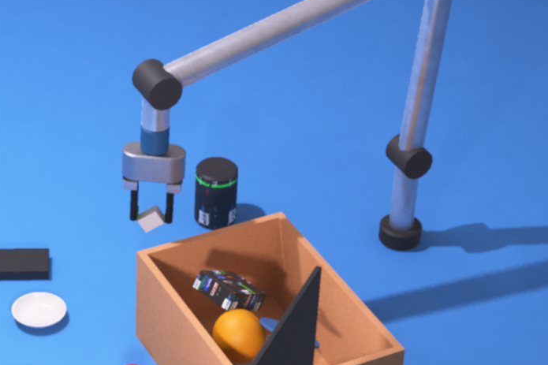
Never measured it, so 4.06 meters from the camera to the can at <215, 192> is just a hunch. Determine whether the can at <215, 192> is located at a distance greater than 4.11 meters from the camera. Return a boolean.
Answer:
false
